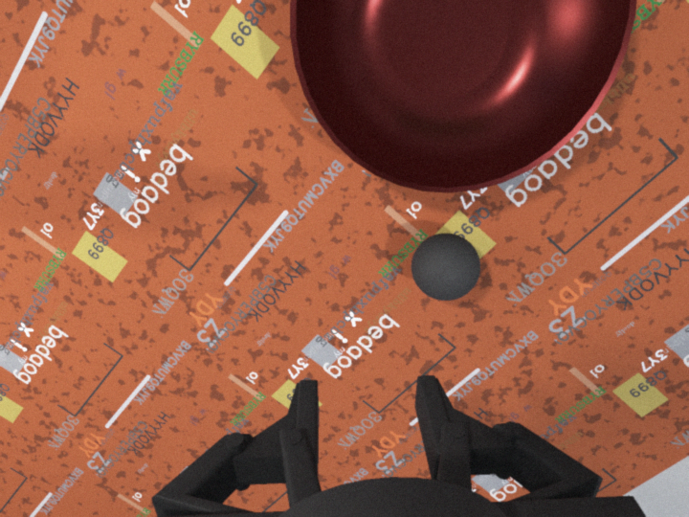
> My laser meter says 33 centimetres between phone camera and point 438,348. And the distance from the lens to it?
33 centimetres
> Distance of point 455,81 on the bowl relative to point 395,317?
16 centimetres
